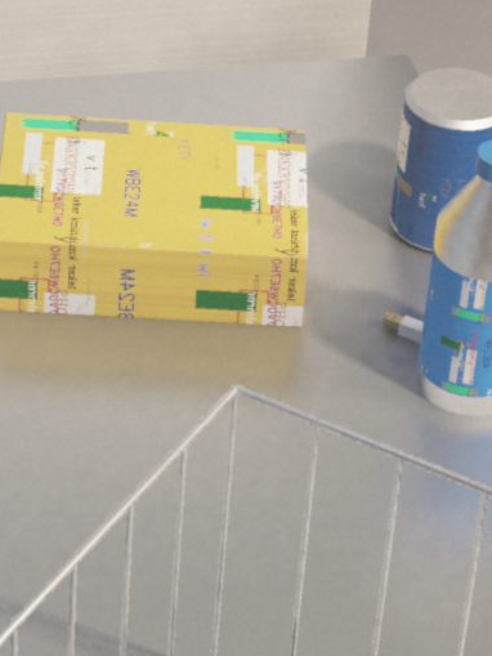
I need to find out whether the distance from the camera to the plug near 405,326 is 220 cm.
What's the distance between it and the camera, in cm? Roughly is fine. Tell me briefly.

189 cm or so.

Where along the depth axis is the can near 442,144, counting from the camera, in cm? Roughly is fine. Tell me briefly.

It's 191 cm away.

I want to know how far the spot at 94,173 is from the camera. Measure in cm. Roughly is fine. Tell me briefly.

Roughly 192 cm from the viewpoint.

